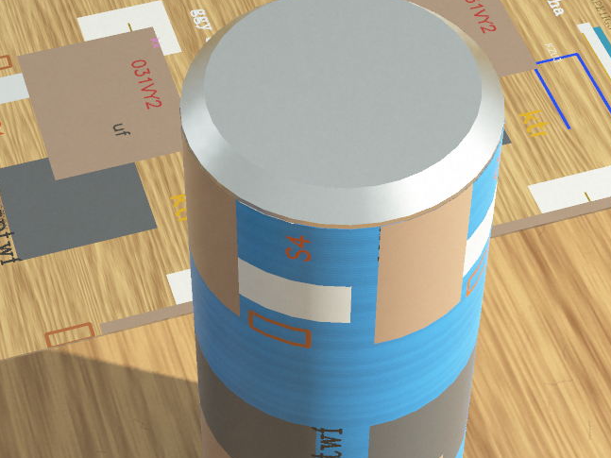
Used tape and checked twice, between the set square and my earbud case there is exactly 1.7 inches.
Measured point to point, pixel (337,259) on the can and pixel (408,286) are 0.6 inches apart.
